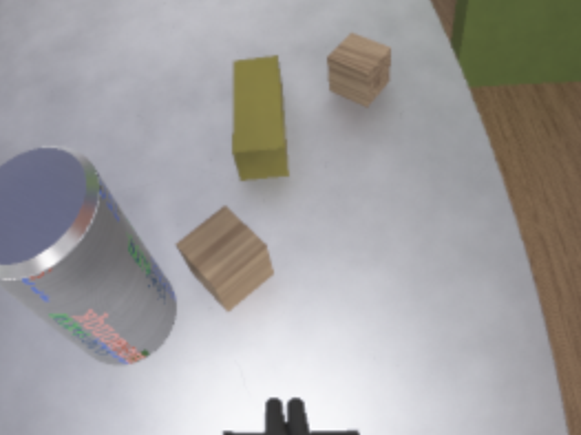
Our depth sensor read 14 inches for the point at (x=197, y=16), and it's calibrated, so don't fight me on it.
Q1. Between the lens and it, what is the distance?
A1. 14 inches

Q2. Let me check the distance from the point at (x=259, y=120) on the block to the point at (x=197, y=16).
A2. 6 inches

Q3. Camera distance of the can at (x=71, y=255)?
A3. 6 inches

